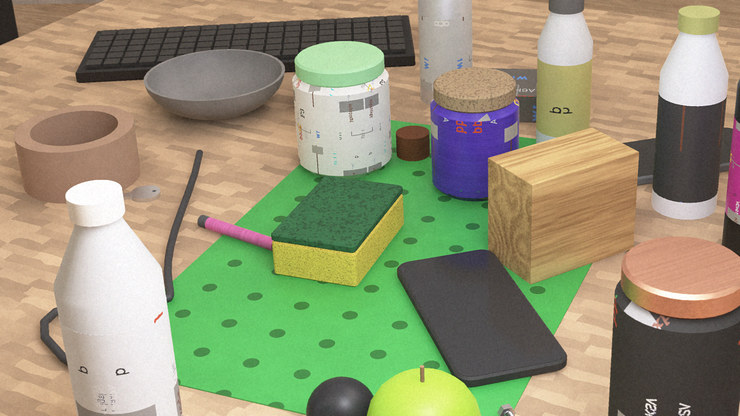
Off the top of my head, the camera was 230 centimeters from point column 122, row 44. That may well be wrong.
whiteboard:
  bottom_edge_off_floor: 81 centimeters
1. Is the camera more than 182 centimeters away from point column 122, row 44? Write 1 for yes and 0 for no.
0
